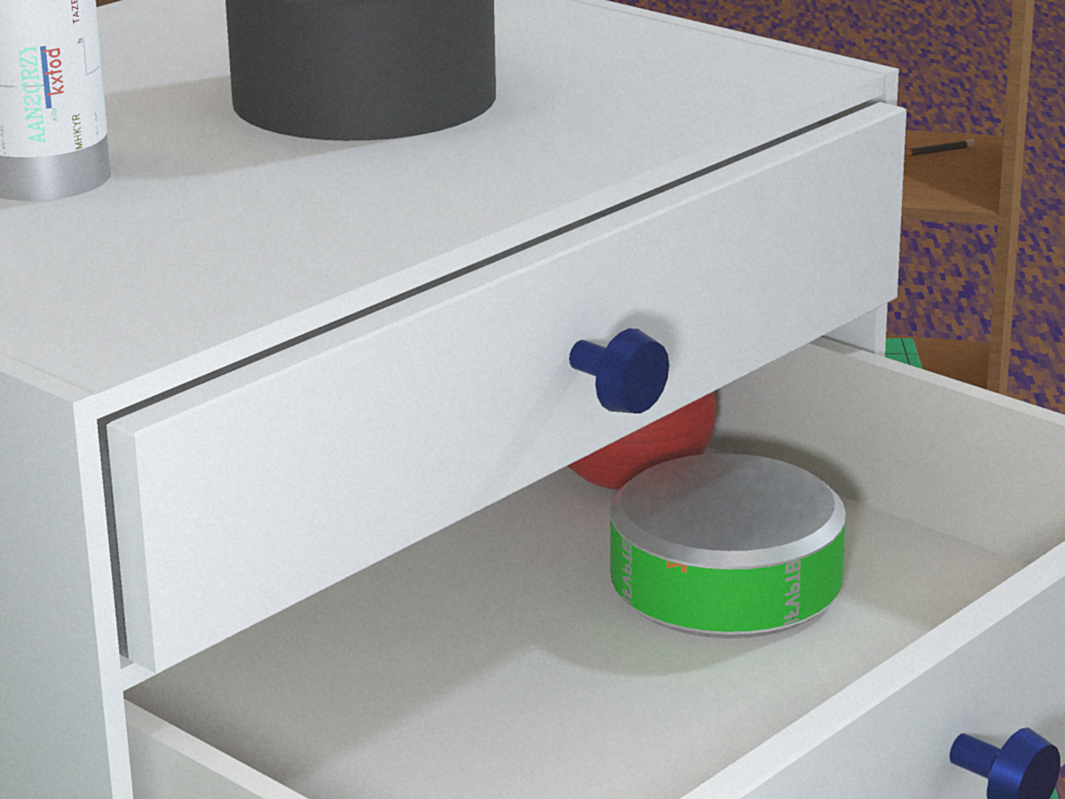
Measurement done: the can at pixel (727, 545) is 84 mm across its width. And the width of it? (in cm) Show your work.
Physical size: about 8.4 cm, as given
No estimate is needed, so the answer is 8.4 cm.
